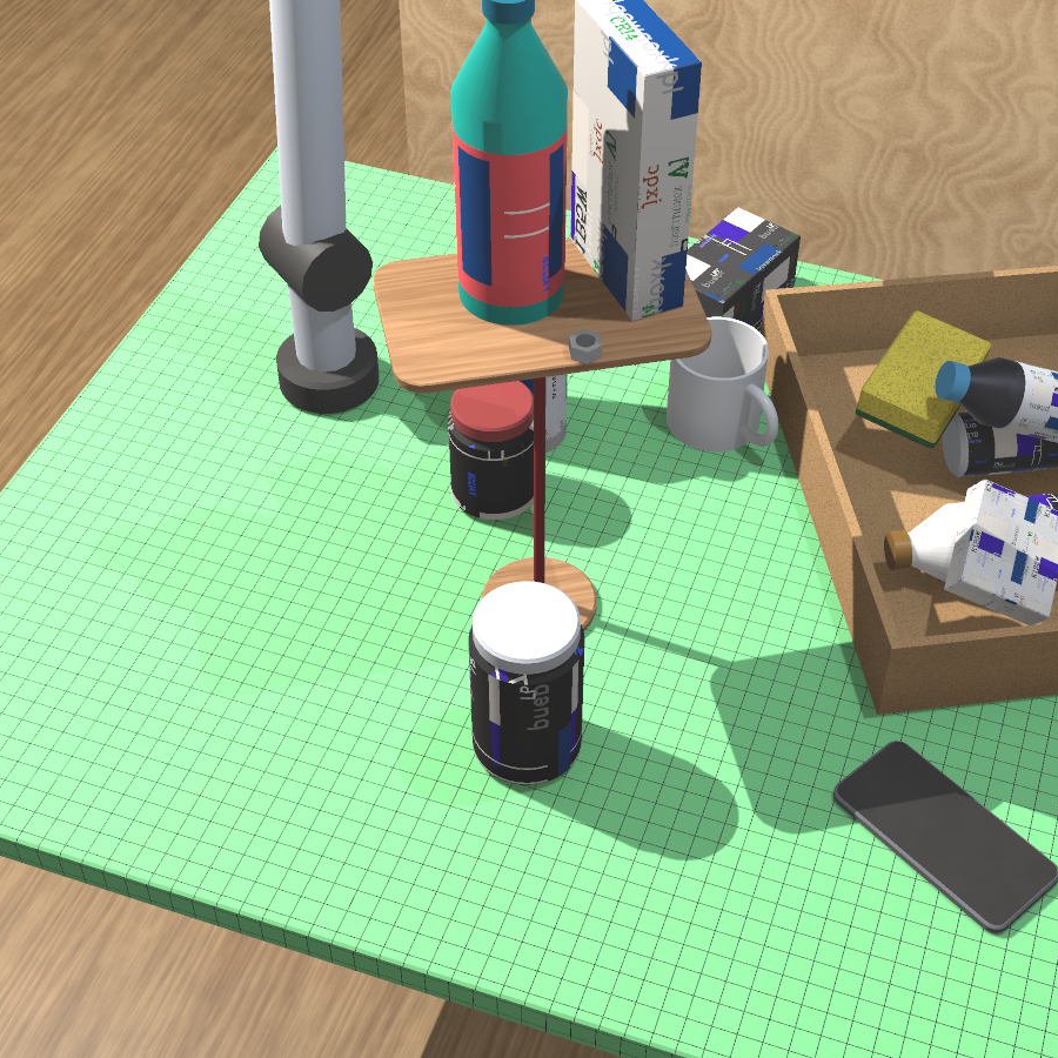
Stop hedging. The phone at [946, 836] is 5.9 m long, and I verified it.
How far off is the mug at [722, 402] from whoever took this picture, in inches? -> 57.3in
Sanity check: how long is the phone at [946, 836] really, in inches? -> About 5.9in, going by the photo. Is 5.9 m a typo?
